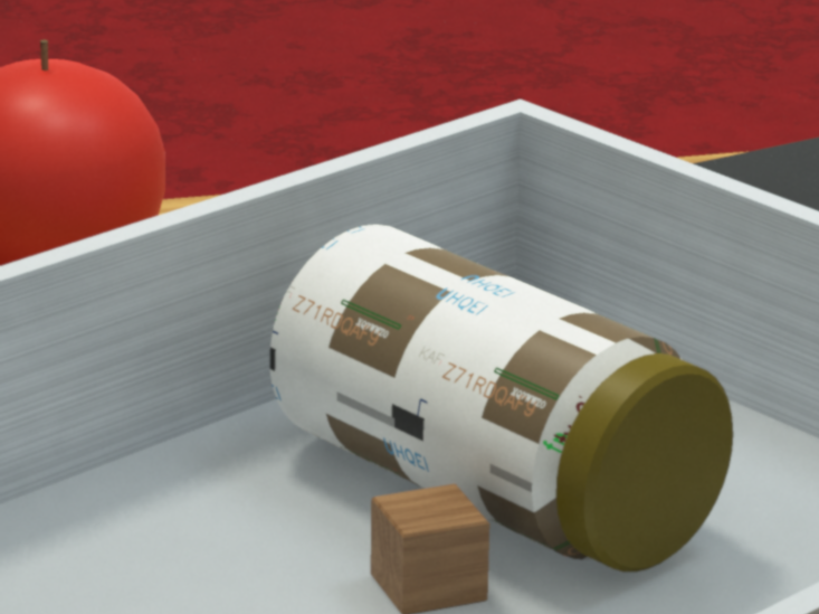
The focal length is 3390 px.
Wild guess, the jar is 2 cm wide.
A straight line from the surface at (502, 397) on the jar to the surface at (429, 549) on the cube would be 5 cm long.
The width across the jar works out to 6 cm.
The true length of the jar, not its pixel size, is 15 cm.
